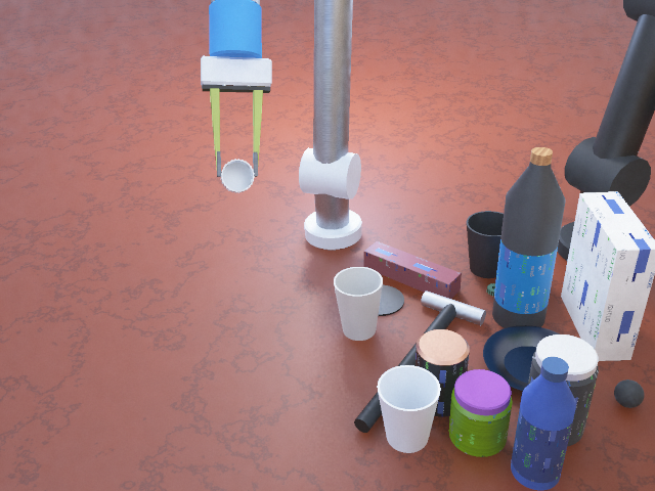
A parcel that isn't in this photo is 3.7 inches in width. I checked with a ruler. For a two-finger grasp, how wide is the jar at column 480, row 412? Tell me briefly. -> Something like 2.9 inches.
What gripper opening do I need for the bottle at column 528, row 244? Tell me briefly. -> Probably around 3.3 inches.
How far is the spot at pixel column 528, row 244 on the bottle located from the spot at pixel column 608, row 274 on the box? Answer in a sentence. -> My estimate is 4.7 inches.
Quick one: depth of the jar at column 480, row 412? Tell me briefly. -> About 33.4 inches.
